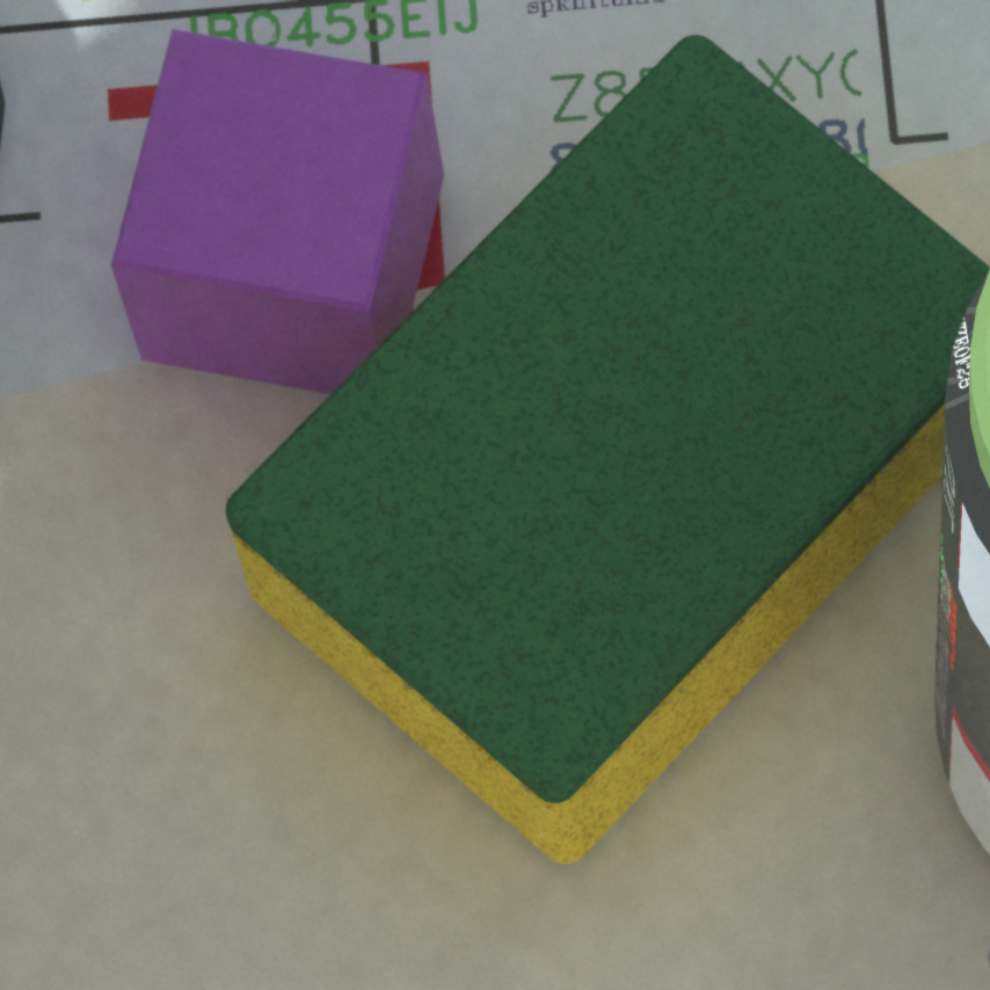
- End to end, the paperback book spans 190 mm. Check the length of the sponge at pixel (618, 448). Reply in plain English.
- The true length of the sponge at pixel (618, 448), not its pixel size, is 115 mm.
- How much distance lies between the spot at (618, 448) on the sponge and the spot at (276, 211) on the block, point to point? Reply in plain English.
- Measured point to point, the spot at (618, 448) on the sponge and the spot at (276, 211) on the block are 67 mm apart.
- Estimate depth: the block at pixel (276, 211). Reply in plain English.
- The range from the camera to the block at pixel (276, 211) is 884 mm.
